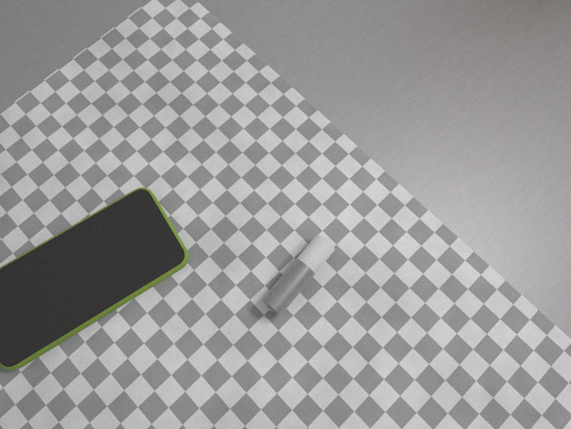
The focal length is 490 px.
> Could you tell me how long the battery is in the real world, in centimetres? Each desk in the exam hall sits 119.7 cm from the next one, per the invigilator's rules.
Roughly 6.6 cm at its longest.
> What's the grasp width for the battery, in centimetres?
My estimate is 1.7 cm.
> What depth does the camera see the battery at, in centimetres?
Around 35.8 cm.
